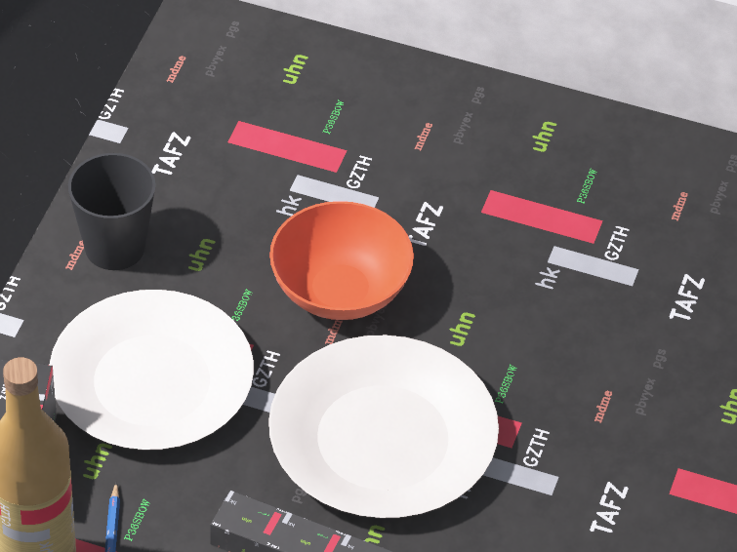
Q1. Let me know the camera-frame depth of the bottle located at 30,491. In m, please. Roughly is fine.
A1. 2.9 m.

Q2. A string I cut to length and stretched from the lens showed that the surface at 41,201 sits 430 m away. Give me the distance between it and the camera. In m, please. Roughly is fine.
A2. It looks closer to 4.6 m, so I'd double-check that 430 m.

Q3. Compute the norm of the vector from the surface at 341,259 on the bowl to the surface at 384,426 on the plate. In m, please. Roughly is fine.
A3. 0.2 m.

